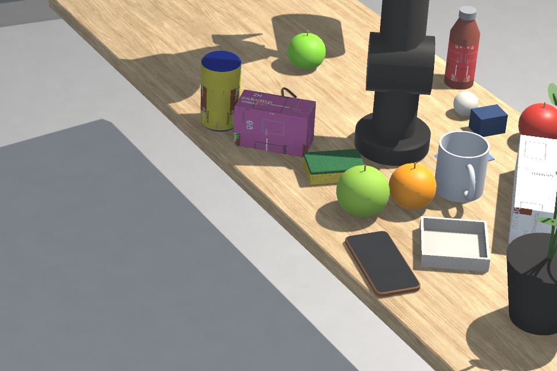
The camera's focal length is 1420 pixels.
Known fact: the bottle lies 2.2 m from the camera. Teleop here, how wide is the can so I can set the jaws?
about 0.06 m
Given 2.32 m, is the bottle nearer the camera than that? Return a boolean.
true
